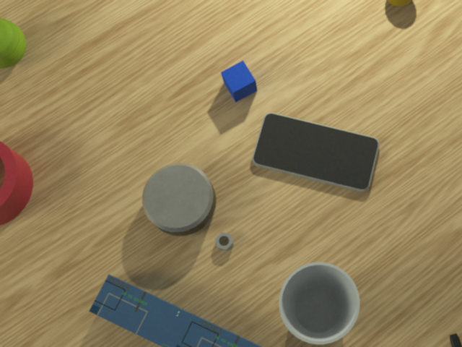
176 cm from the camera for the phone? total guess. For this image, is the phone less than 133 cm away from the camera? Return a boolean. True
